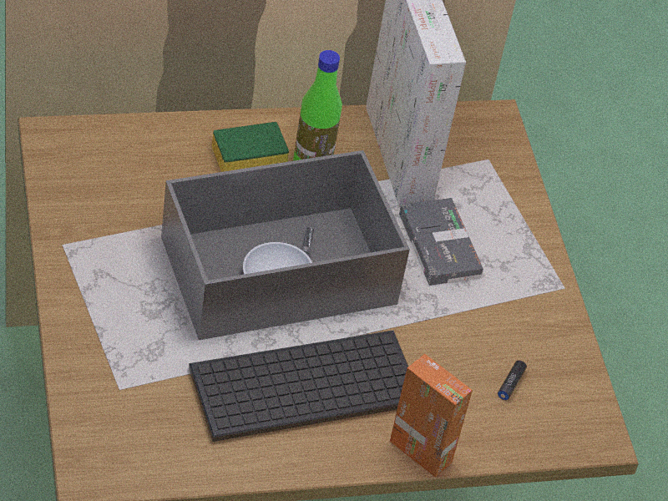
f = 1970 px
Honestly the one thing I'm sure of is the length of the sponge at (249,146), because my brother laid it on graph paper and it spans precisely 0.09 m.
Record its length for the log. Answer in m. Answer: 0.09 m
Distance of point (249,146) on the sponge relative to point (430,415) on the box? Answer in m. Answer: Approximately 0.5 m
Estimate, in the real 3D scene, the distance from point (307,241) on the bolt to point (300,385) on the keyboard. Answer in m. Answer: Approximately 0.22 m
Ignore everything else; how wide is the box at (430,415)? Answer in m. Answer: Approximately 0.08 m
